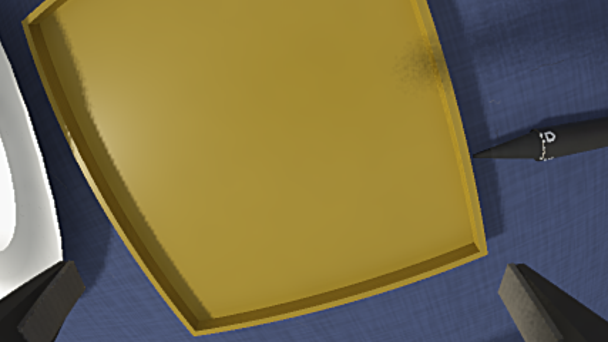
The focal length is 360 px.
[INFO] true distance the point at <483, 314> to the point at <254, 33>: 0.2m
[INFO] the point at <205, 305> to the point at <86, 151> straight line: 0.11m
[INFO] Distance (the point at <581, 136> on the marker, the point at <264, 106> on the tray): 0.15m
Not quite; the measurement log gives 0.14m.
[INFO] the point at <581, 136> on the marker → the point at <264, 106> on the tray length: 0.14m
